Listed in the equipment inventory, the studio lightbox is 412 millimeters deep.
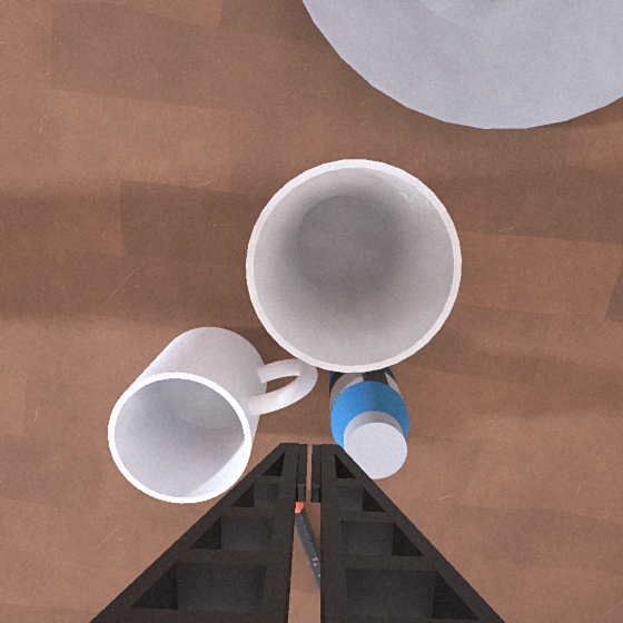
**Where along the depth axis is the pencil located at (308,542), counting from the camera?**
363 millimeters

